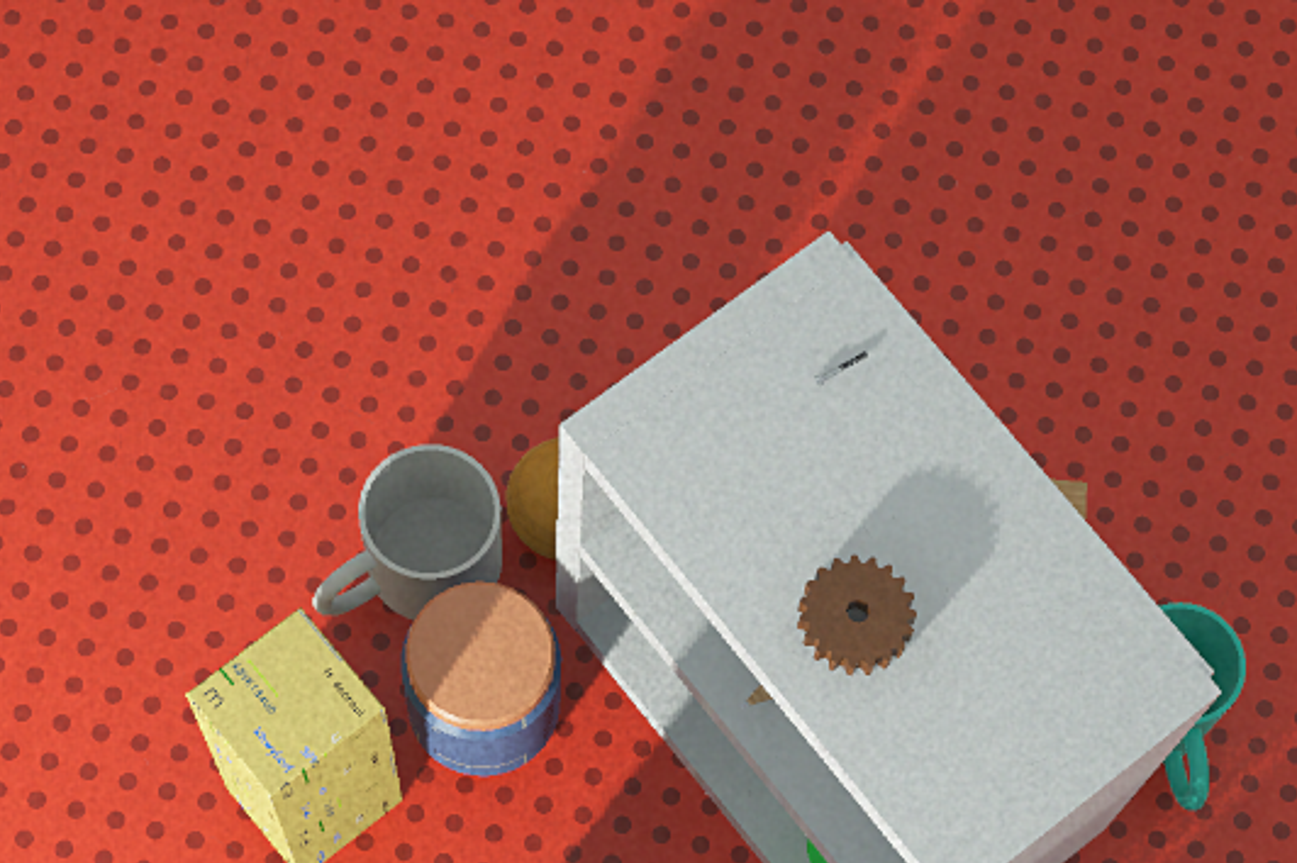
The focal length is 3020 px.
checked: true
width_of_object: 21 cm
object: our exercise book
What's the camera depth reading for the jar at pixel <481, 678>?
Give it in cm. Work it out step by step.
True size ≈ 7.8 cm
Edge pixels: (403, 678), (559, 678)
Size in pixels = 559 − 403 = 156 px
Depth = focal length × true size ÷ size in pixels = 3020 × 7.8 ÷ 156 = 151.0 cm
